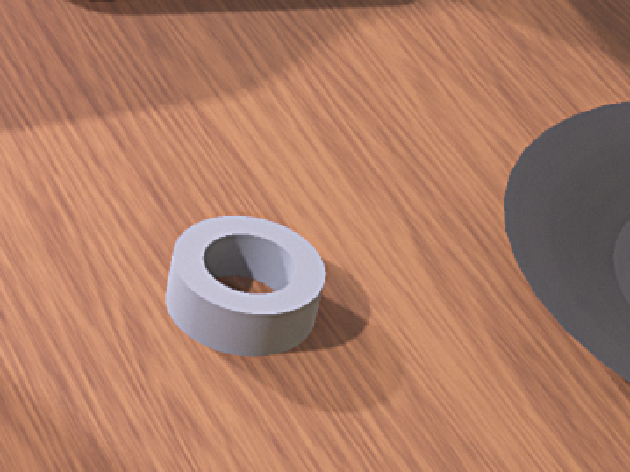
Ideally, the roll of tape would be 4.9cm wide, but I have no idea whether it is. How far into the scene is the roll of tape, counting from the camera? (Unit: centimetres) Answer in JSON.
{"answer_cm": 63.7}

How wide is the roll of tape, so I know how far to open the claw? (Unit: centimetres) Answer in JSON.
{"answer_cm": 5.1}

